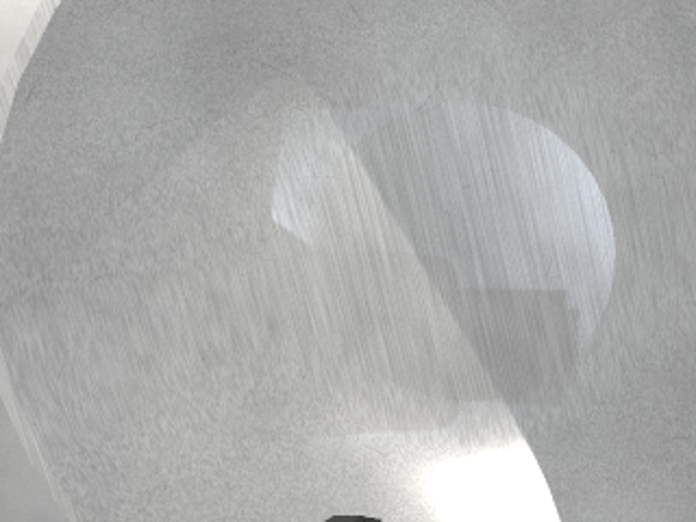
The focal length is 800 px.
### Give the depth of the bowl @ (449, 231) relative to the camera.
203 mm

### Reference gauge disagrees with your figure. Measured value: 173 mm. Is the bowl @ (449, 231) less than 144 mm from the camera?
no

